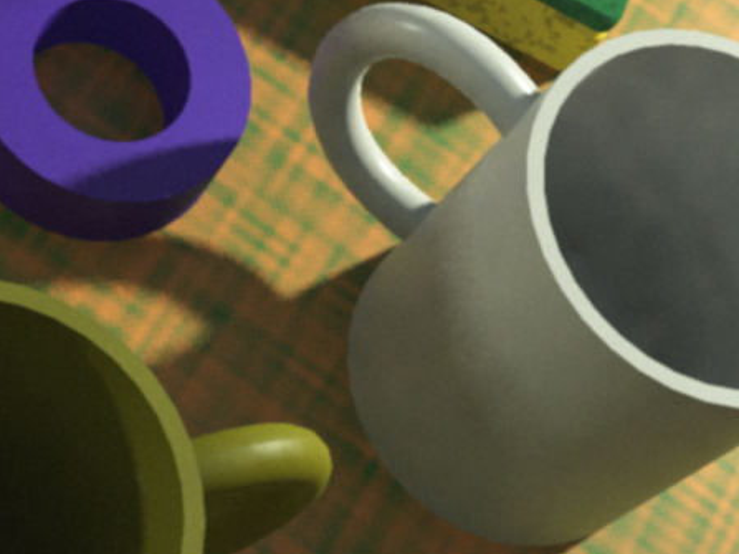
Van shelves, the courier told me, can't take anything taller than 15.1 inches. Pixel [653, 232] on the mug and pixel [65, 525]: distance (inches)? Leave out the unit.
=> 5.8
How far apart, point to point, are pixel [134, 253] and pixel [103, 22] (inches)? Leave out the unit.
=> 1.9
